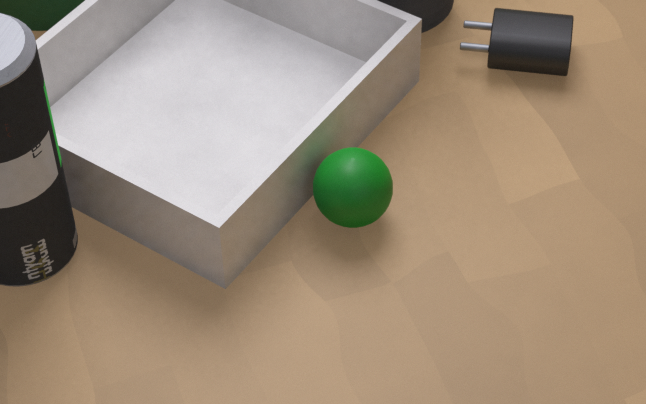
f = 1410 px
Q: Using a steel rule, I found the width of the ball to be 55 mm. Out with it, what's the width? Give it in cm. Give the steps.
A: Physical span ≈ 5.5 cm, as given
There's nothing to calculate: the width is 5.5 cm.
